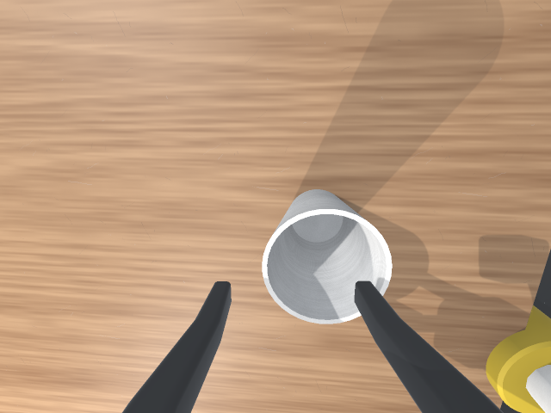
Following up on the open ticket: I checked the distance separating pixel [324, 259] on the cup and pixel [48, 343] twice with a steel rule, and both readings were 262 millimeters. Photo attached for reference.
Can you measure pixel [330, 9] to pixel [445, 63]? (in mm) Straight line: 74 millimeters.
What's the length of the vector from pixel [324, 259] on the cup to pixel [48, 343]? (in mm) Using the given value, 262 millimeters.
